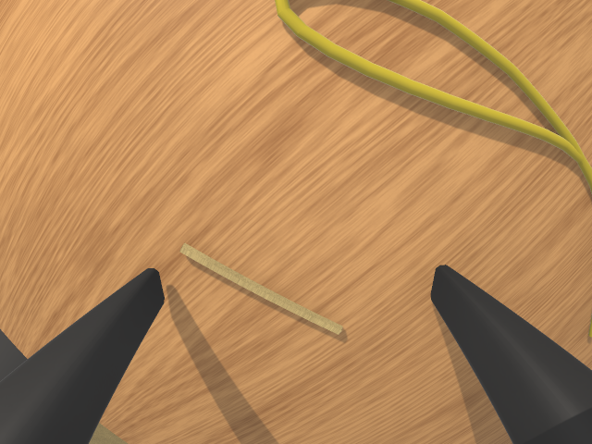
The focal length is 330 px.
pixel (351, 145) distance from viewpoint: 4 inches
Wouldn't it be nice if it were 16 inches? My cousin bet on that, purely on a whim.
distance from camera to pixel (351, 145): 4 inches
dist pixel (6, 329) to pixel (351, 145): 8 inches
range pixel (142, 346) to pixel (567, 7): 9 inches
